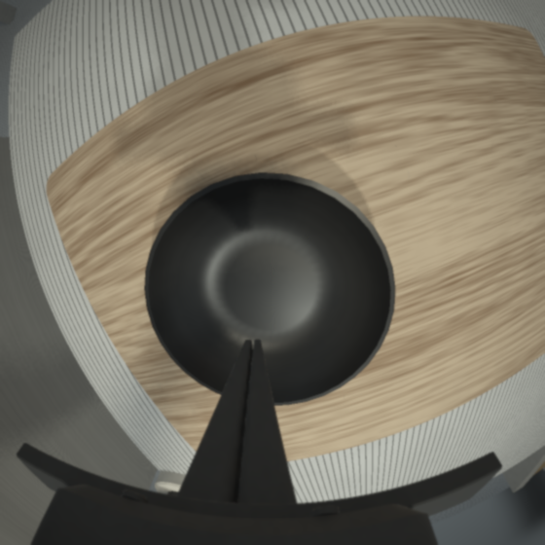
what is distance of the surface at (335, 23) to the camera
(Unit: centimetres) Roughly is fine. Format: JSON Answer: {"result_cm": 12}
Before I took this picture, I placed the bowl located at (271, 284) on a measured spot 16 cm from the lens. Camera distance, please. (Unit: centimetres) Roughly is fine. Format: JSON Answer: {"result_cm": 16}
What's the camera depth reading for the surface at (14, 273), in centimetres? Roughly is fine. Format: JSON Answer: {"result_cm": 31}
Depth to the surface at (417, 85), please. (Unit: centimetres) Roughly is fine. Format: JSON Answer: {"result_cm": 12}
